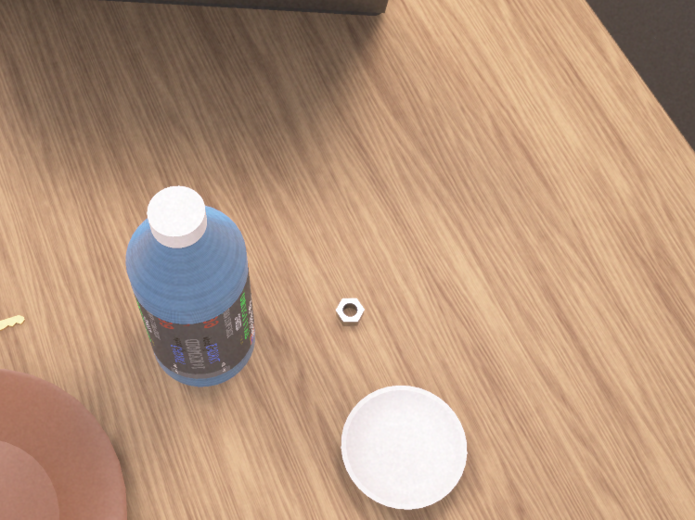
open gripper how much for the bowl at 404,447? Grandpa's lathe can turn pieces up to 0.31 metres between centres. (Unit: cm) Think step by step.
Distance from the camera: about 64.9 cm
Endpoints: (341, 447), (466, 447)
Size in the image = 466 - 341 = 125 px
Focal length: about 1060 px
Actual size = distance from the camera * size in the image / focal length = 64.9 * 125 / 1060 = 7.7 cm
